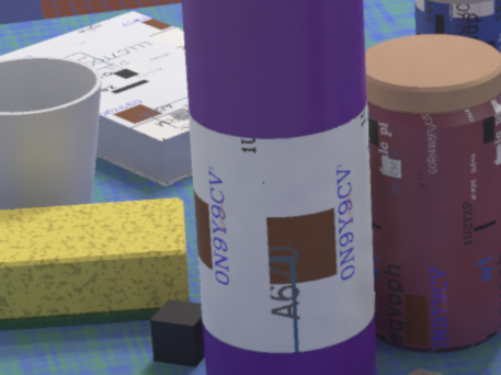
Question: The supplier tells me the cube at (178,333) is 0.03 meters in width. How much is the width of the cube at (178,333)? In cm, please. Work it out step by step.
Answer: Physical span ≈ 3.0 cm (as stated)
No estimate is needed, so the answer is 3.0 cm.
